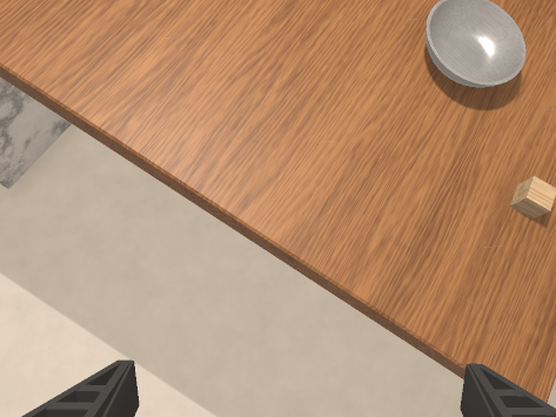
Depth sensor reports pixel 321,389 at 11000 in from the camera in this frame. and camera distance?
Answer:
It looks closer to 41.9 in, so I'd double-check that 11000 in.
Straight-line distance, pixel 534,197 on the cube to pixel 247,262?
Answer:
Approx. 31.5 in.
